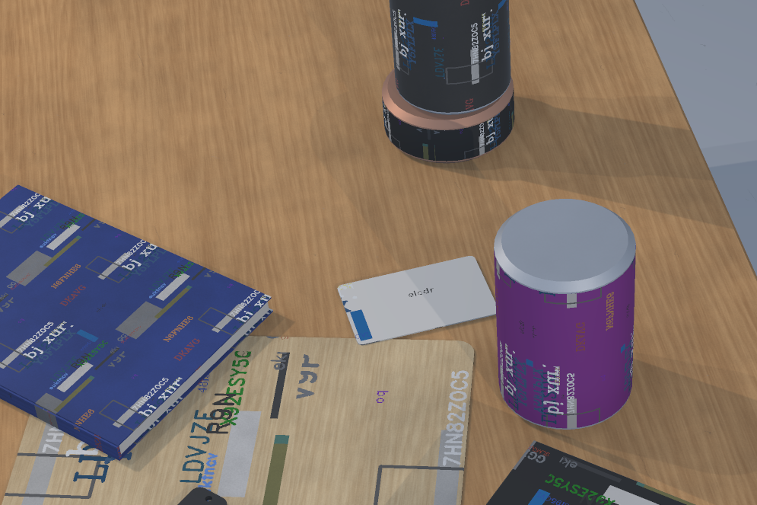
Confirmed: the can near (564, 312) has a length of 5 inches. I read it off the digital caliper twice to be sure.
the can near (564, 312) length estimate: 5 inches.
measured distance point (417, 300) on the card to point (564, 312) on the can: 6.5 inches.
